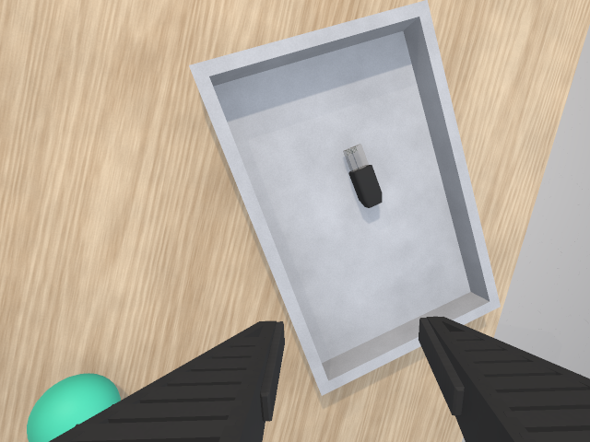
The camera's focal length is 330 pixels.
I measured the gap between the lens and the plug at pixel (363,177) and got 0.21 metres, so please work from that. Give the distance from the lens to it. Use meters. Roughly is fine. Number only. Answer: 0.21
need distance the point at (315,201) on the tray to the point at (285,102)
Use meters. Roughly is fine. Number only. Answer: 0.07
